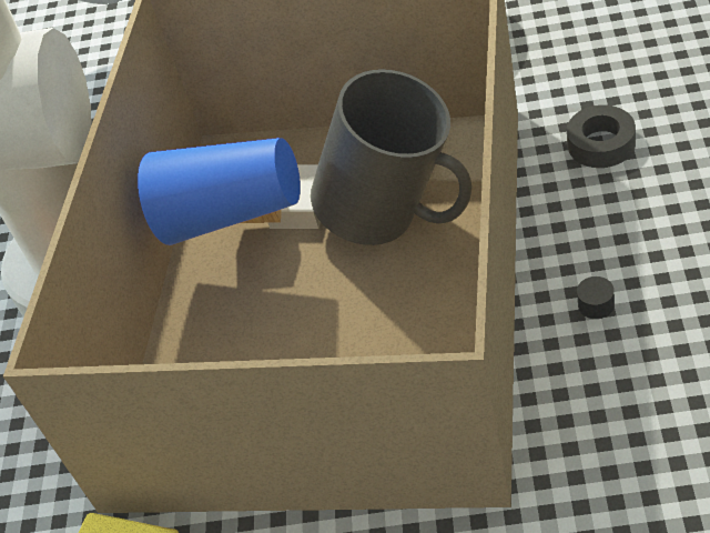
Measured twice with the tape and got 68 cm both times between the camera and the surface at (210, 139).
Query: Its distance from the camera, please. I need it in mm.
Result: 680 mm
